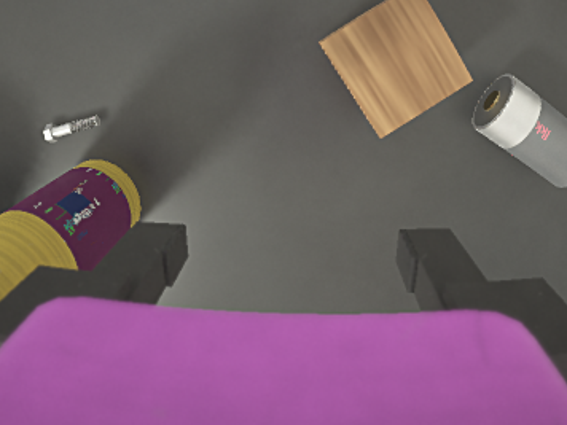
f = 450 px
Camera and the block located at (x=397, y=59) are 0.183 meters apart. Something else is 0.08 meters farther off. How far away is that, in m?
0.263 meters

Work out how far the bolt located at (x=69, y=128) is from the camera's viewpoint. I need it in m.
0.249 meters

